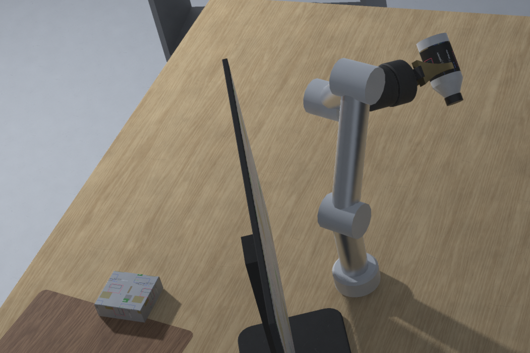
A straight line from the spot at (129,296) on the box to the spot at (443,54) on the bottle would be 0.66 metres long.
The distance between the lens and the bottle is 2.01 metres.
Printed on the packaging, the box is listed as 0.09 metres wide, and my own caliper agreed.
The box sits 1.89 metres from the camera.
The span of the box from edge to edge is 0.09 metres.
